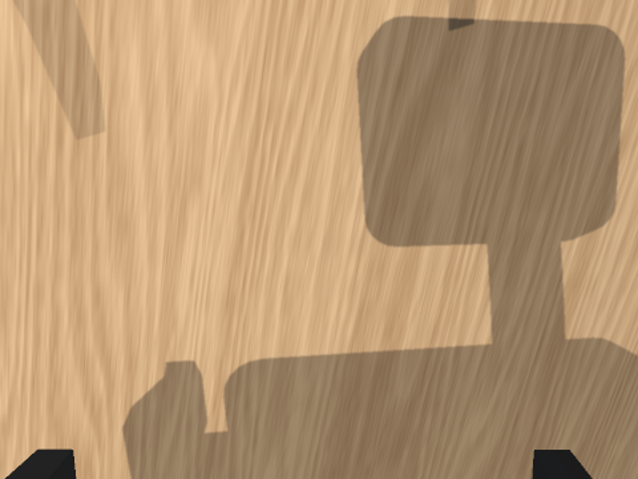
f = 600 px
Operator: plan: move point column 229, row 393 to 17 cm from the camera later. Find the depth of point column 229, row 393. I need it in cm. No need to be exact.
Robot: roughly 19 cm
